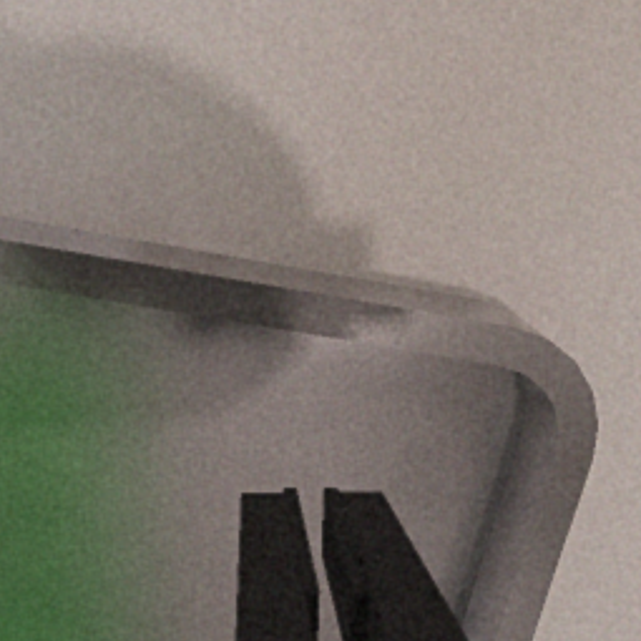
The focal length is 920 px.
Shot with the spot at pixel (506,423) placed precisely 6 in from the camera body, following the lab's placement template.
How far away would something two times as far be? 12 in
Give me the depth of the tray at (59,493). 5.5 in
